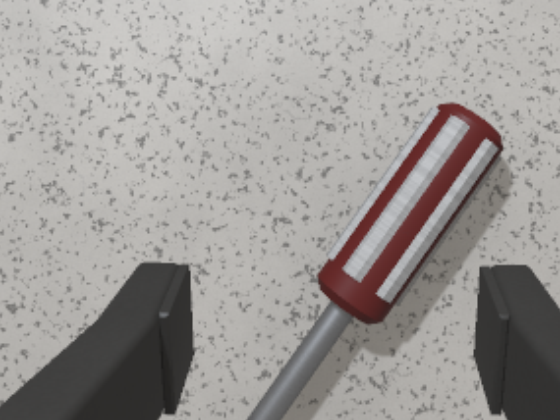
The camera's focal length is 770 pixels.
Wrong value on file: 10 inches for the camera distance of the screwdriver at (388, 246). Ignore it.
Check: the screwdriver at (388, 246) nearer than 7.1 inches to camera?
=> No
